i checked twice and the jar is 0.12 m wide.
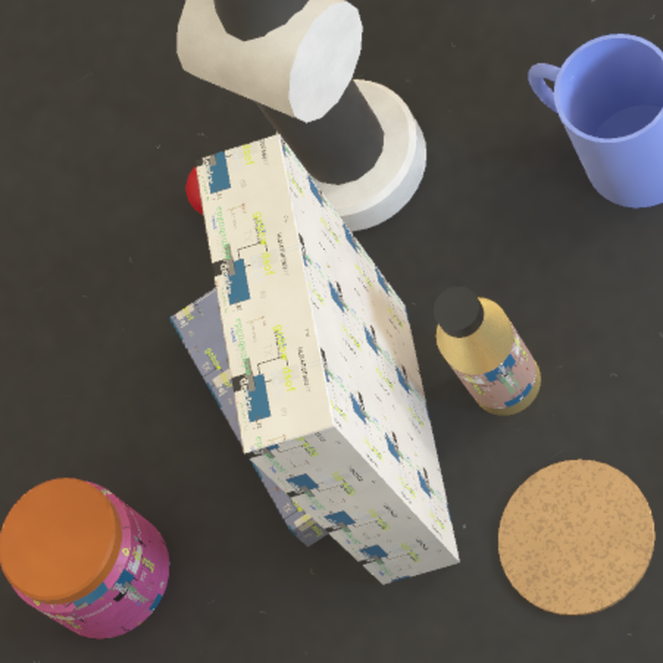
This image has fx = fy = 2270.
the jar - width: 0.12 m.
